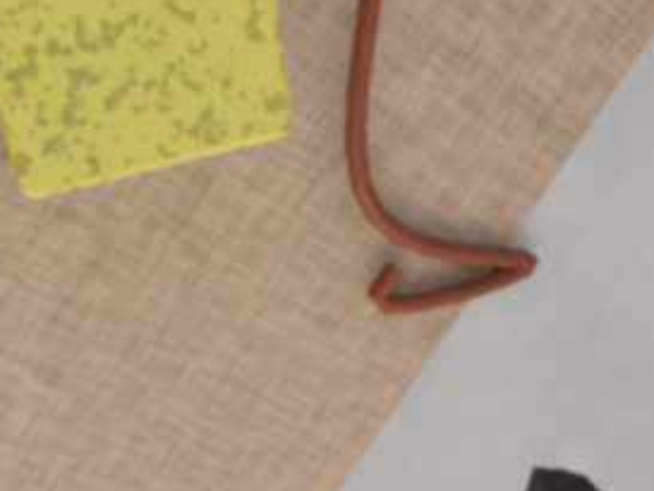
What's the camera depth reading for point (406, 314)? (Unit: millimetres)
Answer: approximately 314 millimetres
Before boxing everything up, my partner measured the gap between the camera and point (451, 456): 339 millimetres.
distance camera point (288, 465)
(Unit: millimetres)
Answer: approximately 316 millimetres
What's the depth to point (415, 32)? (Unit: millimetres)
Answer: approximately 286 millimetres
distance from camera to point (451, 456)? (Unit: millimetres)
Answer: 339 millimetres
